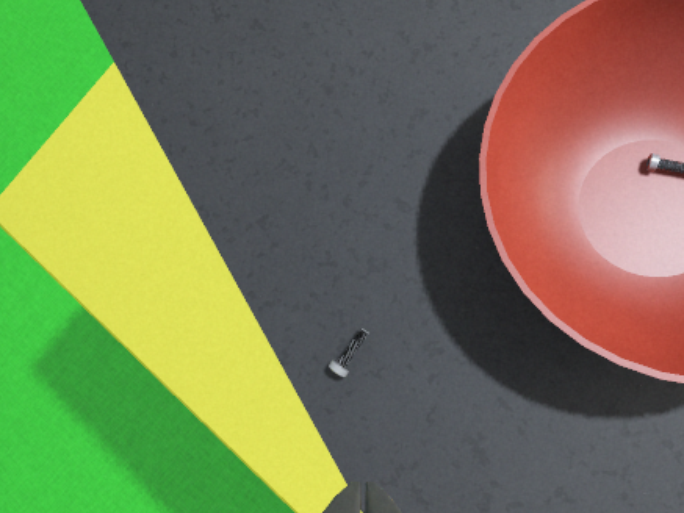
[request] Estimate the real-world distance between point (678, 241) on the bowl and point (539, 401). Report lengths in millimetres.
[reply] The 3D distance between point (678, 241) on the bowl and point (539, 401) comes to 111 mm.
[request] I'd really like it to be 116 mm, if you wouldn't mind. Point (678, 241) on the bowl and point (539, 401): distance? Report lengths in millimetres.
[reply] The vector from point (678, 241) on the bowl to point (539, 401) has a length of 111 mm.
